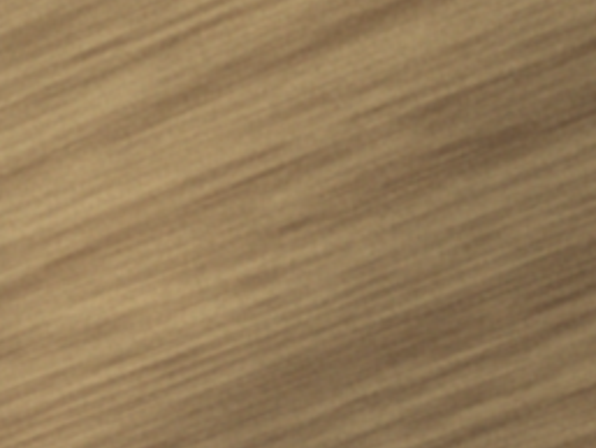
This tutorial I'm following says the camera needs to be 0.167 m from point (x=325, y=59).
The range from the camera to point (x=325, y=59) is 0.205 m.
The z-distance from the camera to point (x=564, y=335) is 0.232 m.
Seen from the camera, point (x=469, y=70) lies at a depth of 0.21 m.
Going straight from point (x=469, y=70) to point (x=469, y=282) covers 0.037 m.
